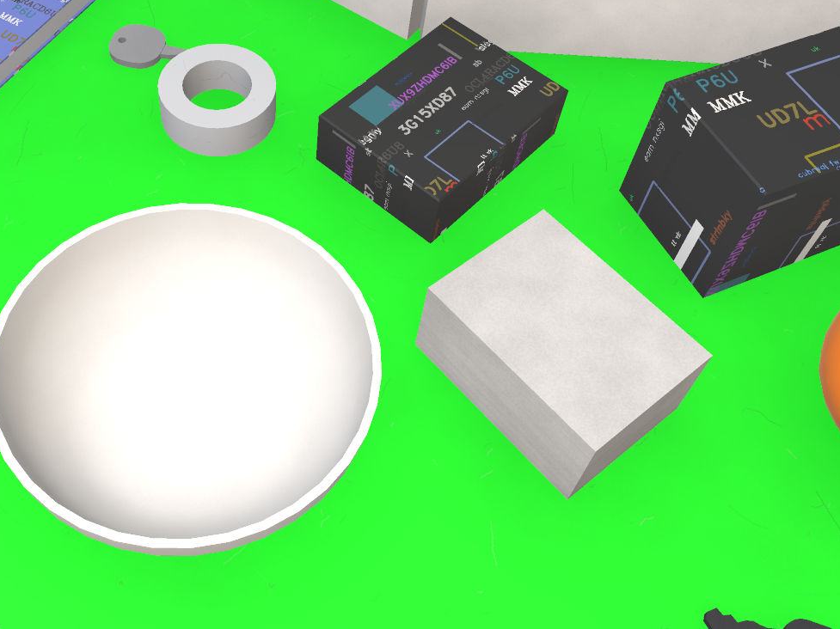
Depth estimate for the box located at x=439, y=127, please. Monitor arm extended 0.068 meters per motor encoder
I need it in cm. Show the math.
True span ≈ 9.6 cm
Opposite edges: (360, 192), (513, 56)
Span in pixels = √((513 − 360)² + (192 − 56)²) = 205 px
Focal length ≈ 1060 px
Distance = focal length × true span ÷ span in pixels = 1060 × 9.6 ÷ 205 = 49.6 cm
